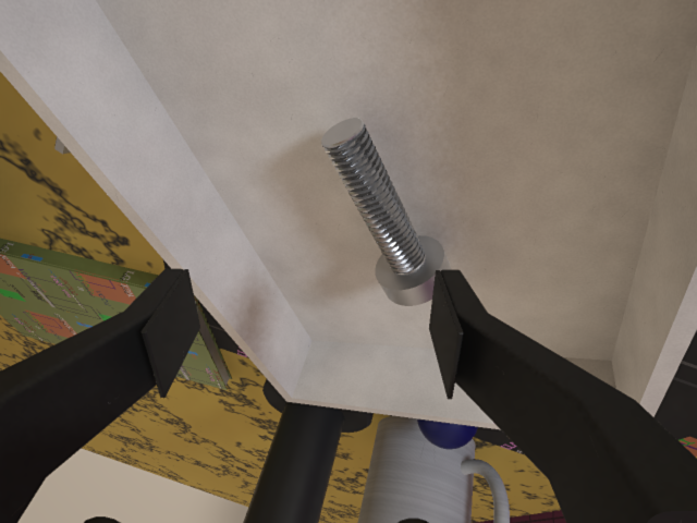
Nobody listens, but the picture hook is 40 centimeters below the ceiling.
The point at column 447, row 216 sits 17 centimeters from the camera.
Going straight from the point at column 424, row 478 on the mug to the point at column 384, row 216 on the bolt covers 24 centimeters.
